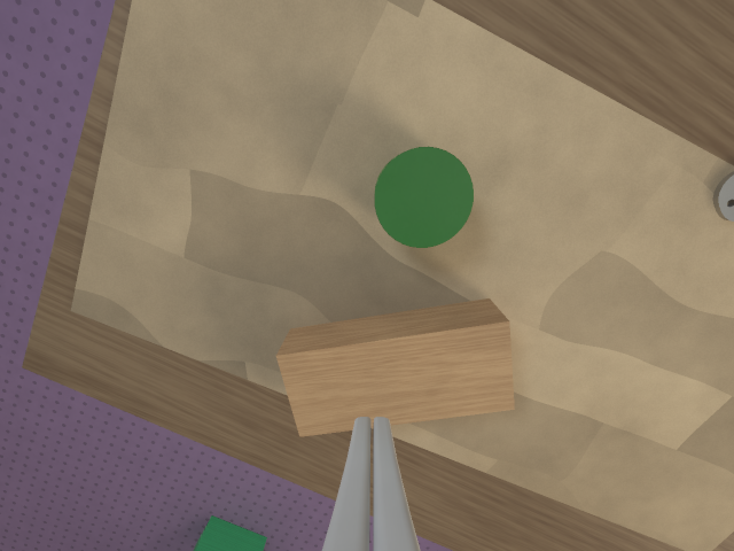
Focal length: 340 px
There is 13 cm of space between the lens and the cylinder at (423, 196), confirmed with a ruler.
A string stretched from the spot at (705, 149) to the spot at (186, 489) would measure 149 cm.
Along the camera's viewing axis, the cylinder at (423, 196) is 13 cm out.
